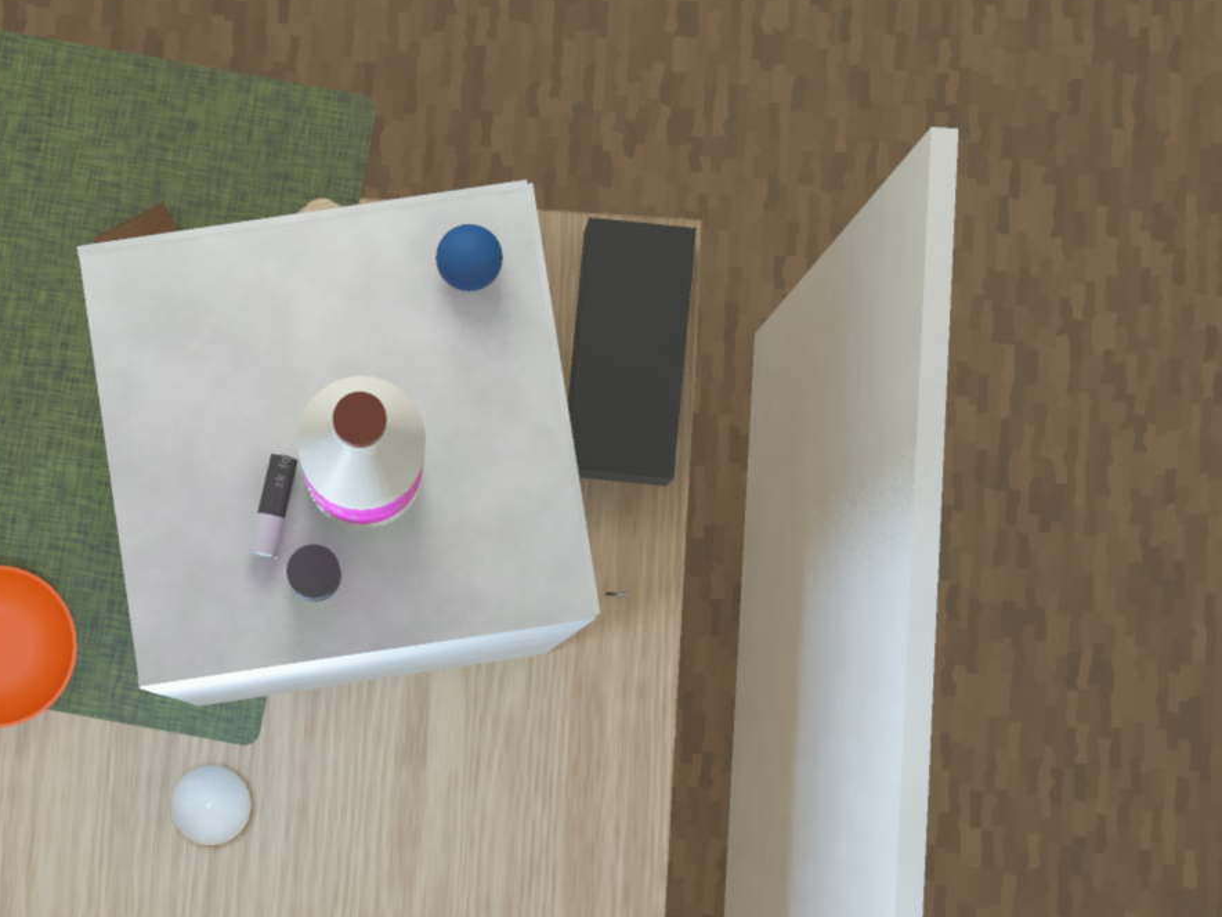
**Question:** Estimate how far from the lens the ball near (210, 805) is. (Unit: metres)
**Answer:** Around 2.51 m.

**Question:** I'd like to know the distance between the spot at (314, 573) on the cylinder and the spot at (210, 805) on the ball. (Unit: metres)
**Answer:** Around 0.64 m.

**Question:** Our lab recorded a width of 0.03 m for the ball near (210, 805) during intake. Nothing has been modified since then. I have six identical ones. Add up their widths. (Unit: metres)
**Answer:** 0.18 m.

